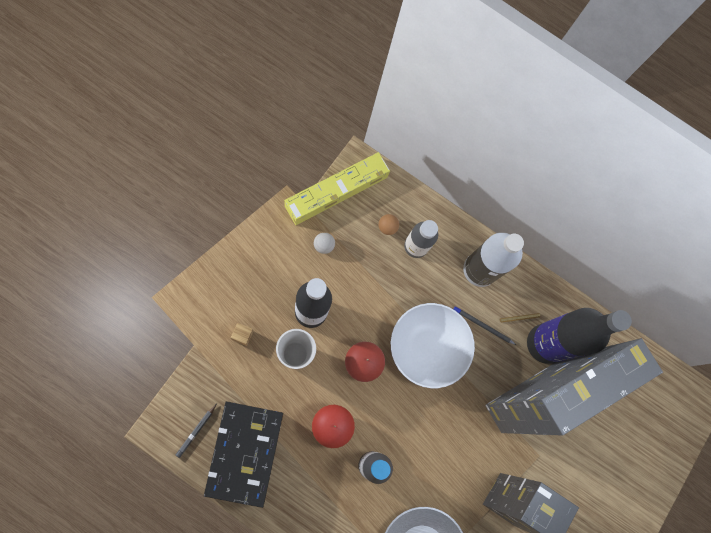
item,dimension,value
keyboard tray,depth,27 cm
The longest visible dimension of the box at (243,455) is 15 cm.
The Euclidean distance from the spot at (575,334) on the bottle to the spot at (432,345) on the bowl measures 27 cm.
